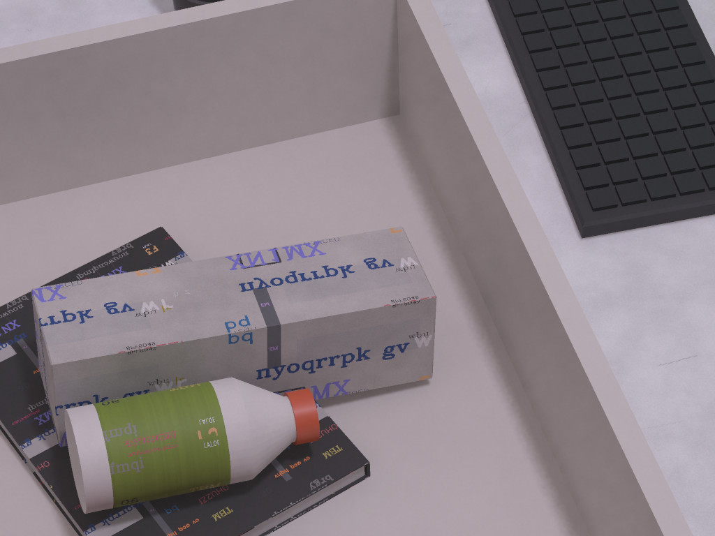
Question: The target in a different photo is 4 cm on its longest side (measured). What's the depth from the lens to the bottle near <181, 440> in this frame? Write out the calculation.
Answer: Physical size ≈ 13.8 cm
Edges: (70, 462), (317, 413)
Size in pixels = sqrt((317 - 70)^2 + (462 - 413)^2) = 252 px
Focal length ≈ 2170 px
Distance from the camera = focal length * physical size / size in pixels = 2170 * 13.8 / 252 = 118.8 cm
